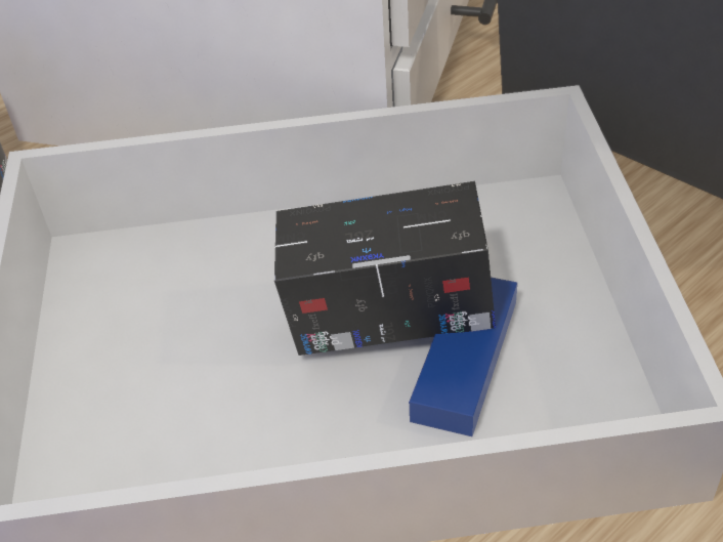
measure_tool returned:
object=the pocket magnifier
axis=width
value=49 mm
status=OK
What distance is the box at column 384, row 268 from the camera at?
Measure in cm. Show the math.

Physical span ≈ 12.3 cm
Opposite edges: (276, 284), (488, 254)
Apparent span = √((488 - 276)² + (284 - 254)²) = 214 px
Focal length ≈ 980 px
Distance from the camera = focal length × physical span / apparent span = 980 × 12.3 / 214 = 56.3 cm
